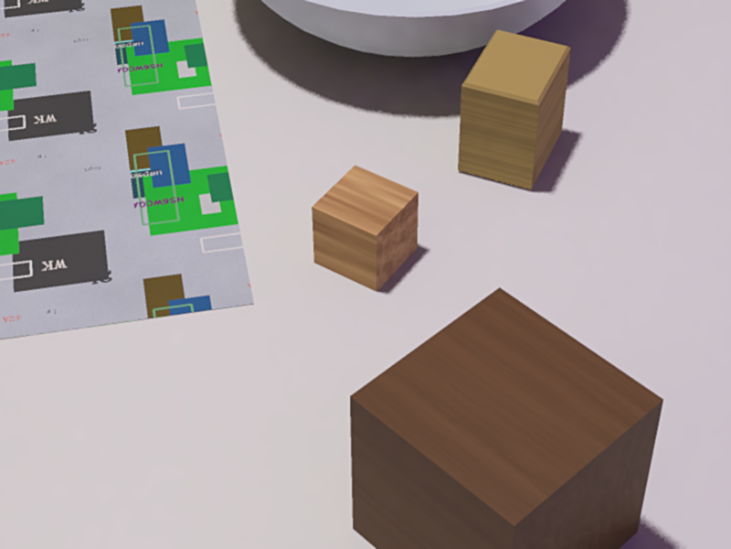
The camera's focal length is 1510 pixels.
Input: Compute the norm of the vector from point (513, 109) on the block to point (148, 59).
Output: ~0.16 metres
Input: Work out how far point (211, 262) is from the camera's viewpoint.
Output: ~0.512 metres
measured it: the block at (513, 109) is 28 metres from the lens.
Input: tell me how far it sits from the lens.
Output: About 0.515 metres, going by the photo. Is 28 metres a typo?
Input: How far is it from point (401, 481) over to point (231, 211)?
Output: ~0.165 metres
